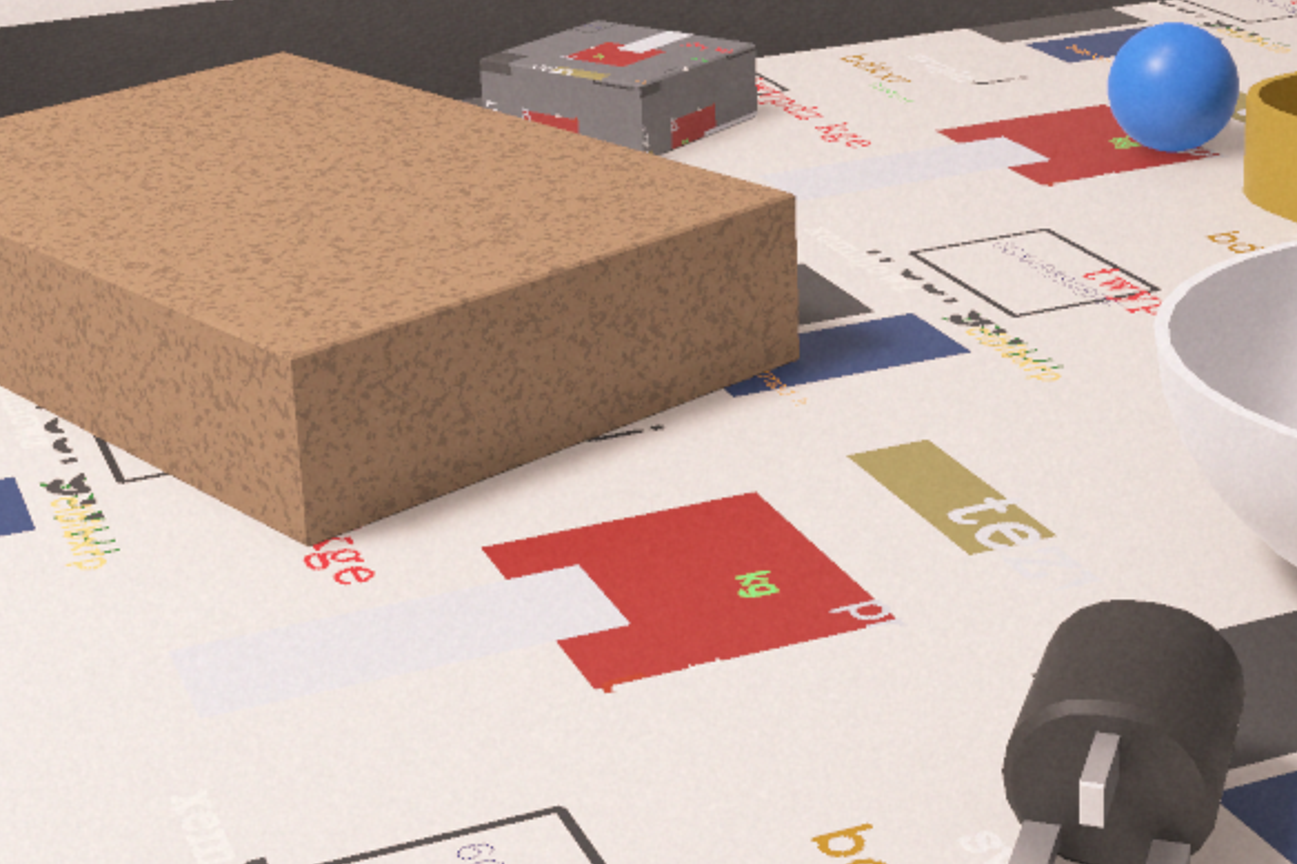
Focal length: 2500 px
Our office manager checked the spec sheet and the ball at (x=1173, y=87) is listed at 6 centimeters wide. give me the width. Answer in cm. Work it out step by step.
Actual size ≈ 6.0 cm, as given
There's nothing to calculate: the width is 6.0 cm.
